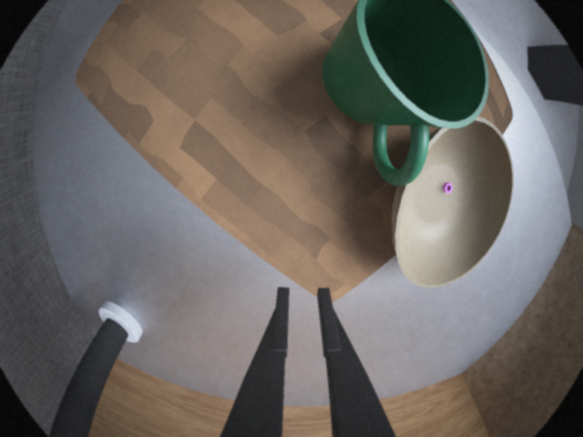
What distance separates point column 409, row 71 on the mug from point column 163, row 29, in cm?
21.1 cm

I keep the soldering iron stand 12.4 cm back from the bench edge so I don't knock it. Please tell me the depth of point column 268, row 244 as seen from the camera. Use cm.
18 cm

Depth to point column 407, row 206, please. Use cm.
16.2 cm

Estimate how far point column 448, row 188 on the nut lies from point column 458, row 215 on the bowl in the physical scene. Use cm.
3.8 cm

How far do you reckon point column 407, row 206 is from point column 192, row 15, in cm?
25.4 cm

